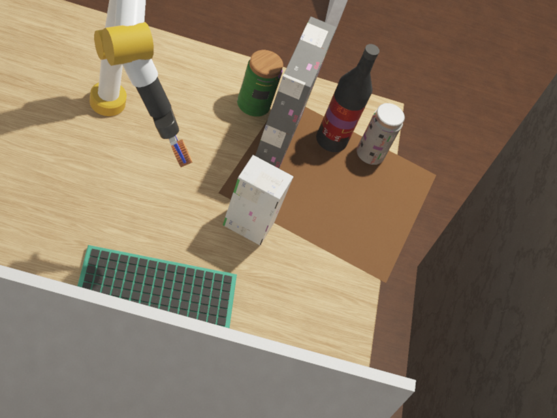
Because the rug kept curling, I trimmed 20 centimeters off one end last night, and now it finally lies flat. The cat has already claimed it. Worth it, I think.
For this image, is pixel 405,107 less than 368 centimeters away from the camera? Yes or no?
yes
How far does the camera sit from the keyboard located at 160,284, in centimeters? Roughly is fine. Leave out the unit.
170
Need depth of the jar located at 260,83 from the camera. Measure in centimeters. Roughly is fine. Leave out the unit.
191
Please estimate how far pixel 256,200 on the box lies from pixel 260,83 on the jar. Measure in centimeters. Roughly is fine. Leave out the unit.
33
